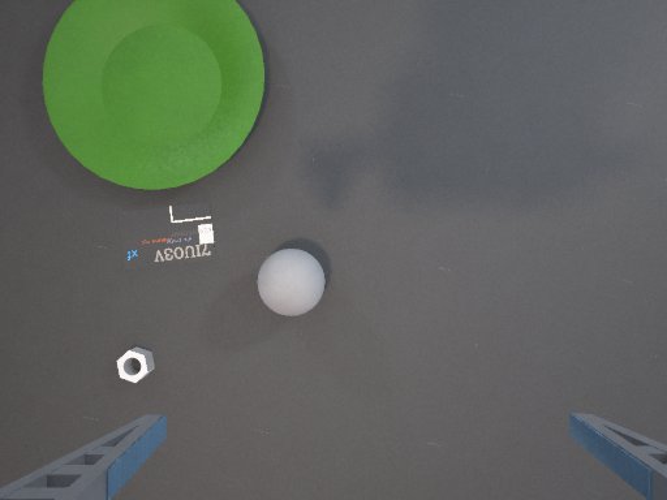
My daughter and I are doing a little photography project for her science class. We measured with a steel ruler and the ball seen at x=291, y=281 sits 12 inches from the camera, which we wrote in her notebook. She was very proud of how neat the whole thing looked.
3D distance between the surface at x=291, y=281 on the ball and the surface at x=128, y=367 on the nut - 7 inches
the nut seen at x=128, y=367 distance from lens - 14 inches
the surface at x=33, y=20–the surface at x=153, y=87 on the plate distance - 5 inches
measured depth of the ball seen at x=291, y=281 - 12 inches
